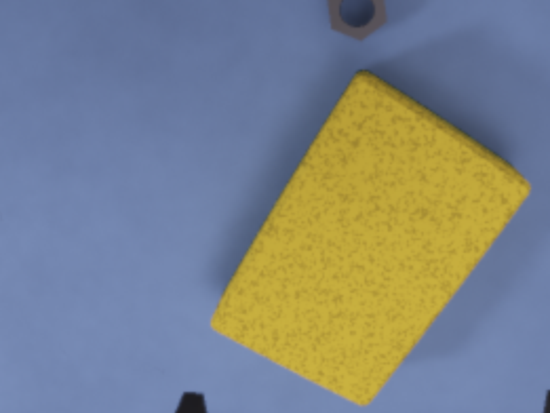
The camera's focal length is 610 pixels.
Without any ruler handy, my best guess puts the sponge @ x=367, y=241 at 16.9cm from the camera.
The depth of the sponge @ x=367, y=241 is 20.9cm.
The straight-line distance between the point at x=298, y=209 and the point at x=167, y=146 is 6.2cm.
